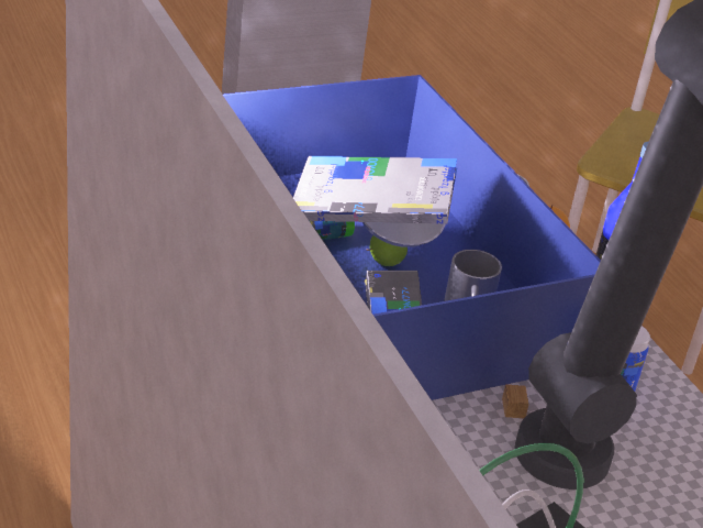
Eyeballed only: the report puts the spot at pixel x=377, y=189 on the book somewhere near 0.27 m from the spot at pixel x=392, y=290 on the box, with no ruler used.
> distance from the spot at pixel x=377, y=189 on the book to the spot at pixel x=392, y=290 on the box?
It comes to 0.23 m.
